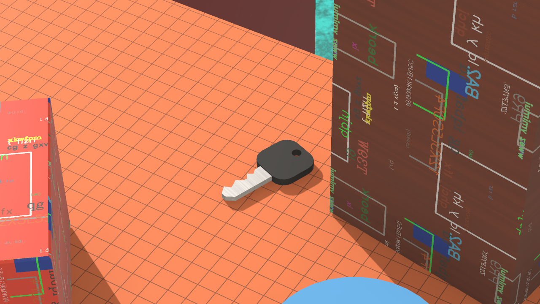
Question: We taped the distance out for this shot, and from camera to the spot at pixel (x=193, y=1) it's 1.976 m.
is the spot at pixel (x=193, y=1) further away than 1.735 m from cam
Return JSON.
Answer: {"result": true}

